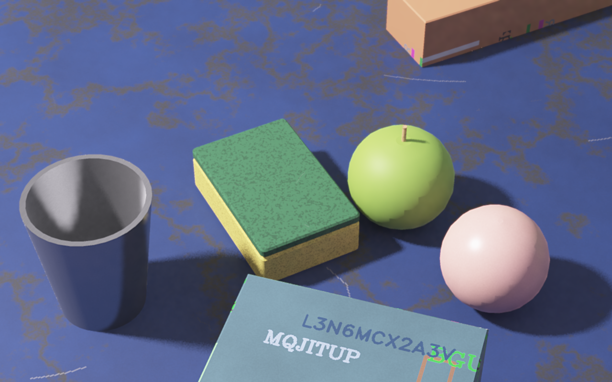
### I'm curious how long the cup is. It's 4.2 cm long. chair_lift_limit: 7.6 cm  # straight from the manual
4.2 cm end to end.

